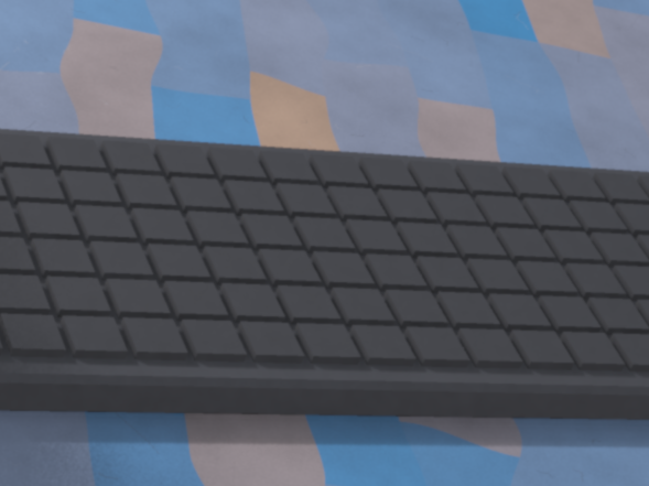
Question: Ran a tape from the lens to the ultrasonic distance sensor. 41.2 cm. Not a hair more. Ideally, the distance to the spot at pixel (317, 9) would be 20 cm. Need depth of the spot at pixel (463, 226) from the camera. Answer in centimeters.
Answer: Approx. 80.1 cm

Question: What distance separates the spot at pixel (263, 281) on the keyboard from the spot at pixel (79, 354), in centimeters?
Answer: Approx. 8 cm

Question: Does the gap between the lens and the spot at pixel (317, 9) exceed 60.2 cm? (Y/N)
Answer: Y

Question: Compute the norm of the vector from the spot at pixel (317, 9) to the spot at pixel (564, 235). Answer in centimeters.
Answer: Approx. 17.4 cm

